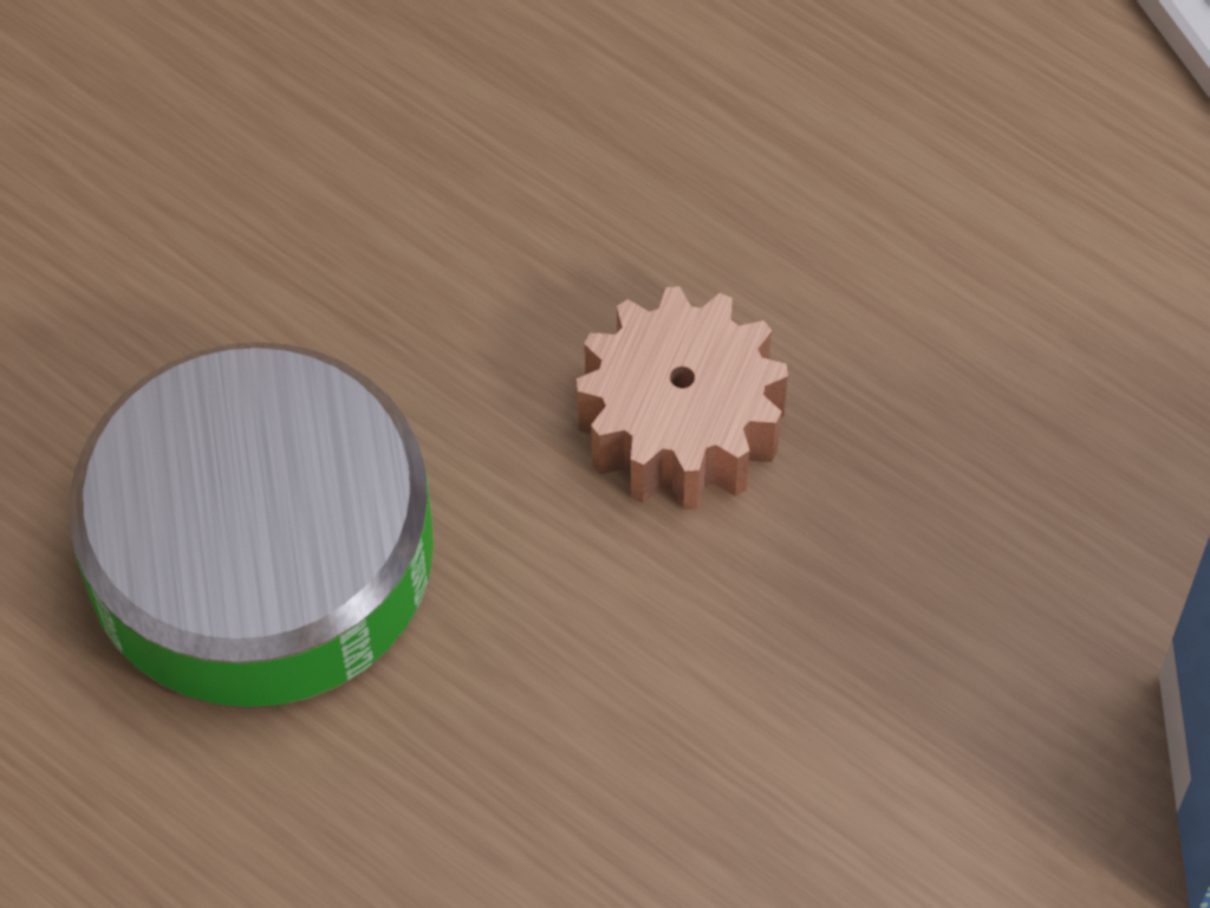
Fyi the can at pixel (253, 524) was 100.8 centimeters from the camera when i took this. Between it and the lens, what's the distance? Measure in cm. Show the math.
Distance from the camera ≈ 100.8 cm, as given
Answer: 100.8 cm
